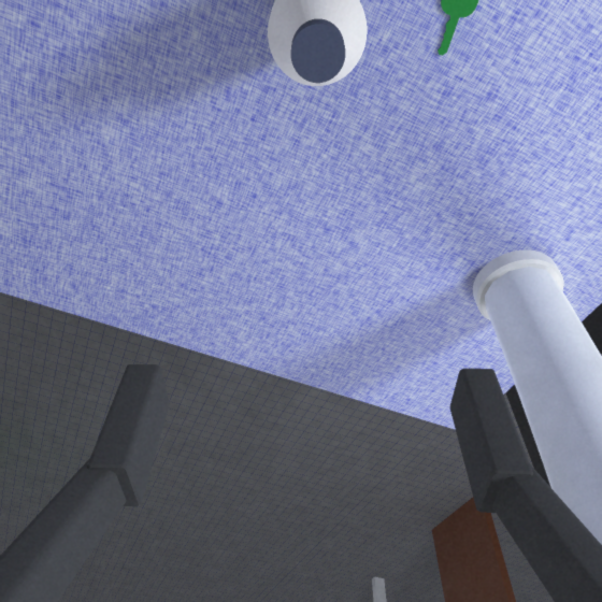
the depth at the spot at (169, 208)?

509 mm

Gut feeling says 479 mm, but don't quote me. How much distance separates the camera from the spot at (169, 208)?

509 mm

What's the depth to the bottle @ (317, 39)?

275 mm

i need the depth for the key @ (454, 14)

394 mm

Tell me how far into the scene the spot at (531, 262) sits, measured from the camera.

522 mm

